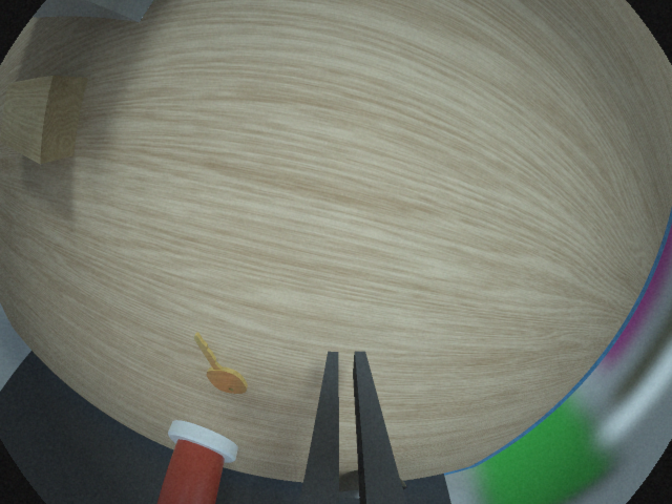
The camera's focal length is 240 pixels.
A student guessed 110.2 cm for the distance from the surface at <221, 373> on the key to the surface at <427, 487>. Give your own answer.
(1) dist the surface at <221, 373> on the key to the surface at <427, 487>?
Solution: 69 cm
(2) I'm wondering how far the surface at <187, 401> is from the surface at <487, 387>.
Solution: 27.3 cm
